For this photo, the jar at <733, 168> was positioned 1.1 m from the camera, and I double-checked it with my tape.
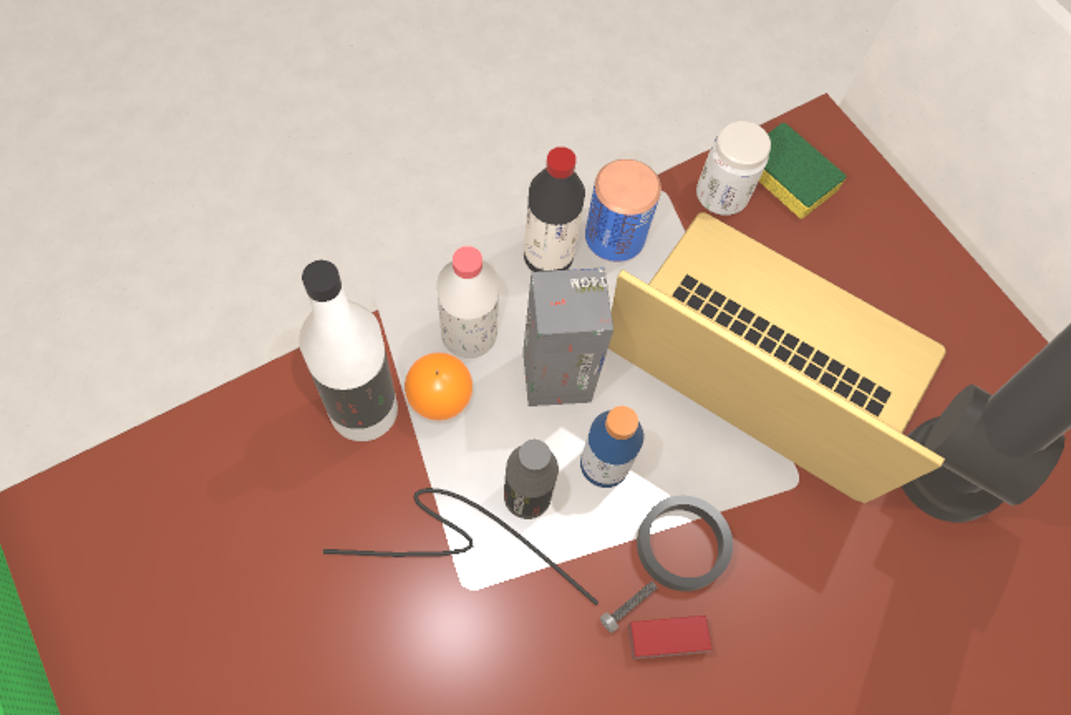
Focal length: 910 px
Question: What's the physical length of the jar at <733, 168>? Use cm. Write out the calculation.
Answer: Depth ≈ 110.0 cm (your figure)
Edges: (716, 211), (751, 123)
Size in the image = √((751 − 716)² + (211 − 123)²) = 95 px
Real size = depth × size in the image / focal length = 110.0 × 95 / 910 = 11.5 cm
